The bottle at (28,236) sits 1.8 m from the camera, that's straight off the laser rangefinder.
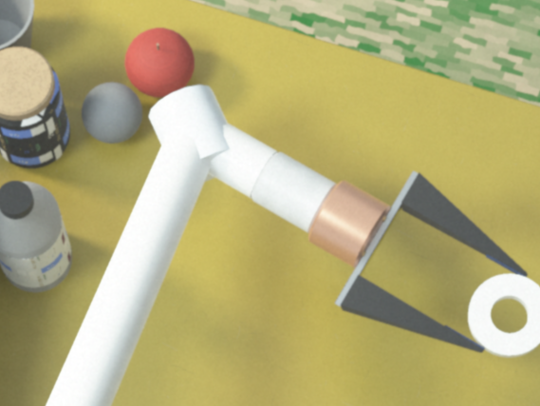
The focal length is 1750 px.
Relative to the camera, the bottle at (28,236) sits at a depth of 1.8 m.
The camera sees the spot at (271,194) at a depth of 1.79 m.
